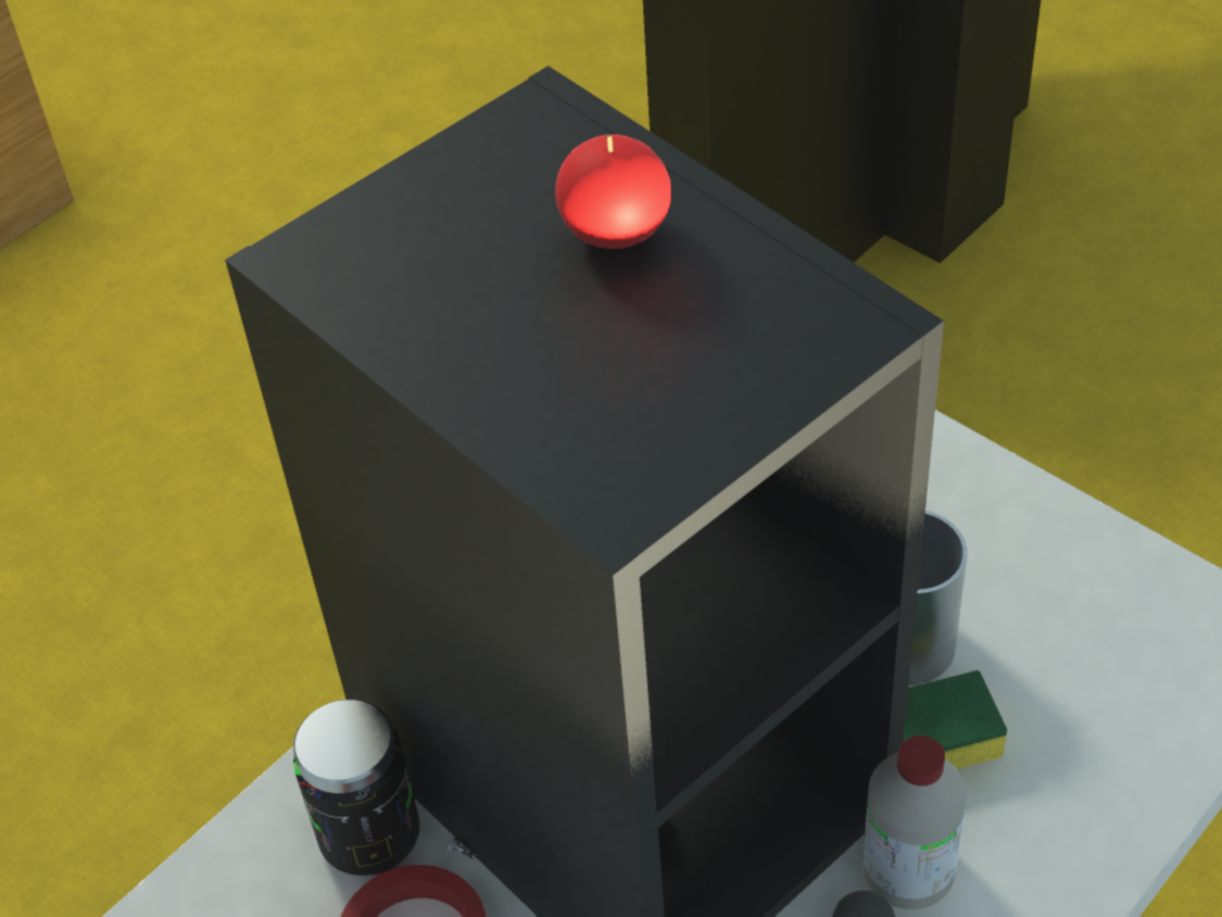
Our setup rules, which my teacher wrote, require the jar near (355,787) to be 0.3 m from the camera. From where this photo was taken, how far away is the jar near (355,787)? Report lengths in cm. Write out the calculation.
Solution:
Physical span ≈ 7.0 cm
Opposite edges: (304, 800), (408, 774)
Span in the image = √((408 − 304)² + (800 − 774)²) = 107 px
Focal length ≈ 1980 px
Distance = focal length × physical span ÷ span in the image = 1980 × 7.0 ÷ 107 = 129.5 cm
